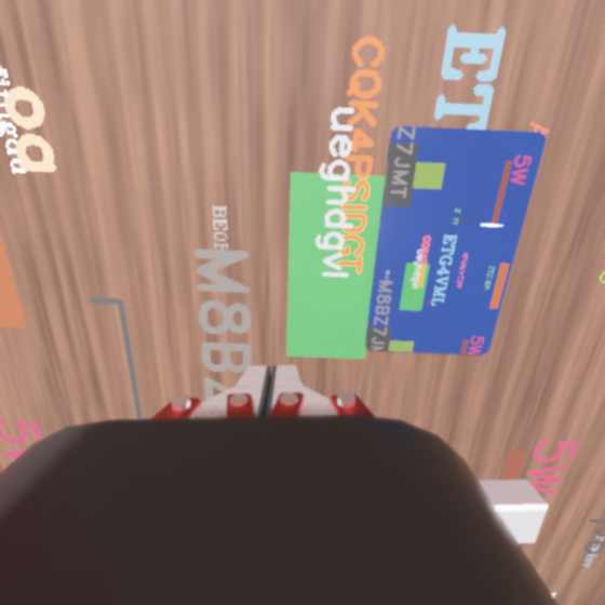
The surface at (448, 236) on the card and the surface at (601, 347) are 8.8cm apart.
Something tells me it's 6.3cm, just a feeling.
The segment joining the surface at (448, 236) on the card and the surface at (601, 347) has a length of 8.8cm.
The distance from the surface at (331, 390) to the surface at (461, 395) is 6.1cm.
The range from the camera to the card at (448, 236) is 11.1cm.
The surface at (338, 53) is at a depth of 9.4cm.
